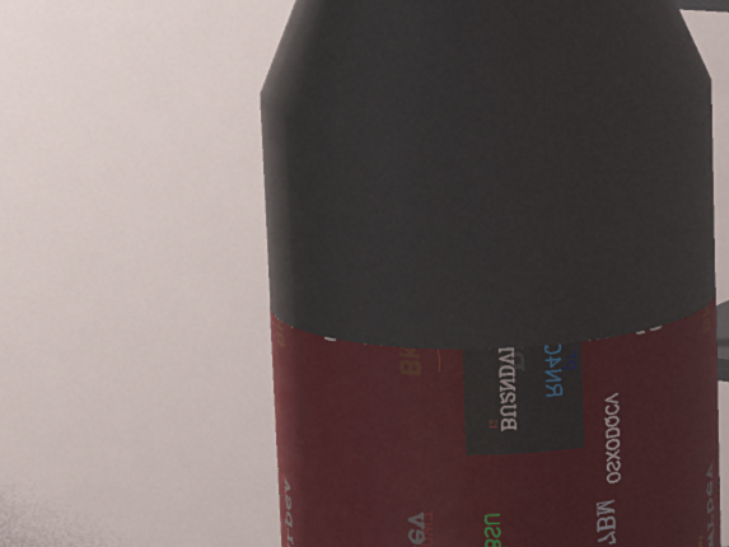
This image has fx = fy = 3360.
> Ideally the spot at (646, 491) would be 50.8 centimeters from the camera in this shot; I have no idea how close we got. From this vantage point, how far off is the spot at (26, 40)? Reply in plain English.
The distance from the camera to the spot at (26, 40) is 360.9 centimeters.
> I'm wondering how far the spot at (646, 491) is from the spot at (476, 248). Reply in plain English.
The spot at (476, 248) and the spot at (646, 491) are 5.2 centimeters apart.
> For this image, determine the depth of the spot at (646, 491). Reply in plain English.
In camera coordinates, the spot at (646, 491) has a depth of 54.8 centimeters.
